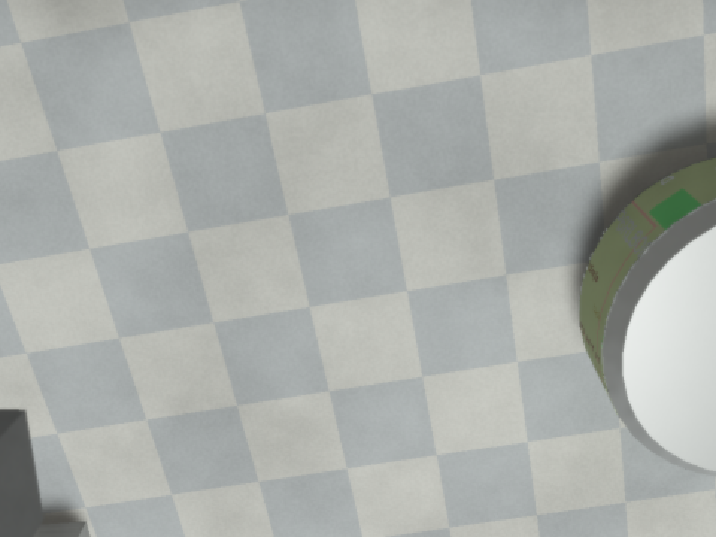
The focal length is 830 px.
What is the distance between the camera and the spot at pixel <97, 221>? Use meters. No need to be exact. 0.23
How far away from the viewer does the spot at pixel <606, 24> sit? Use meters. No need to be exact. 0.21
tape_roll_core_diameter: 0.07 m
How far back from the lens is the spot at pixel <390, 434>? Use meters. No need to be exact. 0.26
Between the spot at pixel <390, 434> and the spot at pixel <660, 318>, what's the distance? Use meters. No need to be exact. 0.09
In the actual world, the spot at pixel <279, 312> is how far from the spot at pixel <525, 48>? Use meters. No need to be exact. 0.1
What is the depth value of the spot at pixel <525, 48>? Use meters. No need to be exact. 0.21
